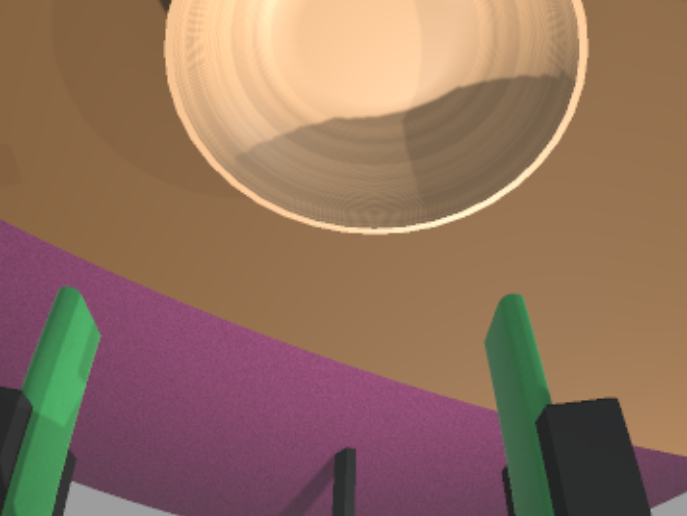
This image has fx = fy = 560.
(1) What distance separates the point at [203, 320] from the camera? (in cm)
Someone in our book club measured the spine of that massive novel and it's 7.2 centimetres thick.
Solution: That's 194.9 centimetres.
